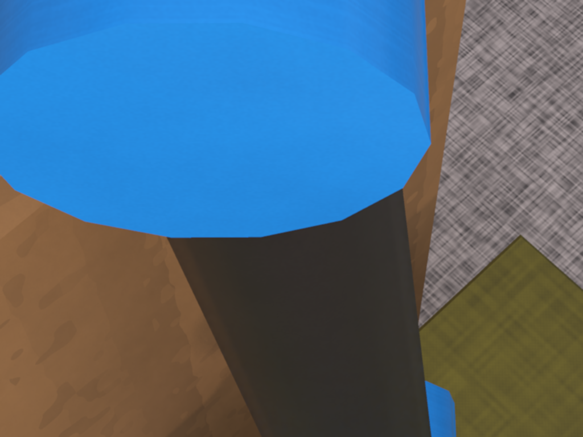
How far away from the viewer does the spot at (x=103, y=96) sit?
That's 22.5 centimeters.
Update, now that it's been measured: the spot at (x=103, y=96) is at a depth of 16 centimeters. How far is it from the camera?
According to the information above, 16 centimeters.
